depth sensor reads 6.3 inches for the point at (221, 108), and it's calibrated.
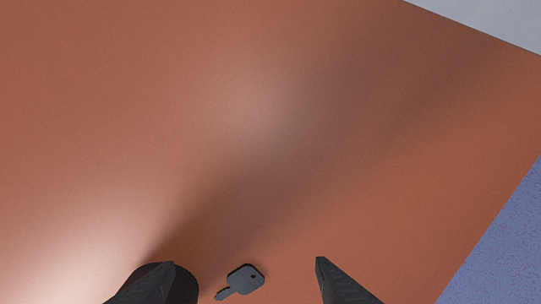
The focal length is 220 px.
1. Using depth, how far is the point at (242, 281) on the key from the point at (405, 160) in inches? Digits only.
7.3
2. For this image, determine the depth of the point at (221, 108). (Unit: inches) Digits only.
6.3
